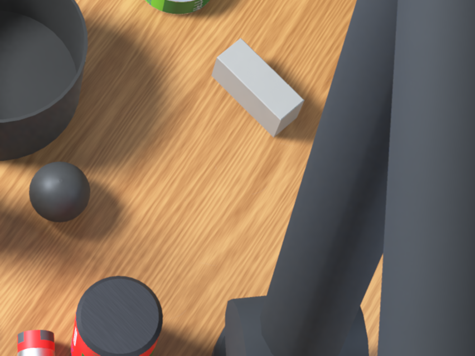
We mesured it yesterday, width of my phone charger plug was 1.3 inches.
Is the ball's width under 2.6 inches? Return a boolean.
true
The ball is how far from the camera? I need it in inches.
50.2 inches
